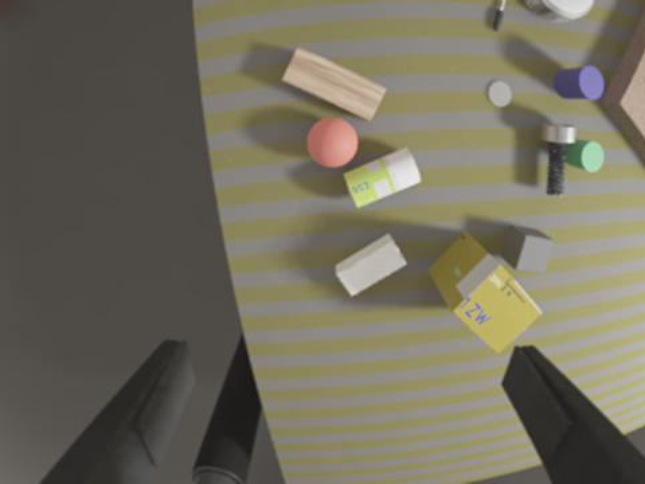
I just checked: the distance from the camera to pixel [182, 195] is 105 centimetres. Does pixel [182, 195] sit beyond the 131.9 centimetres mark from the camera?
No
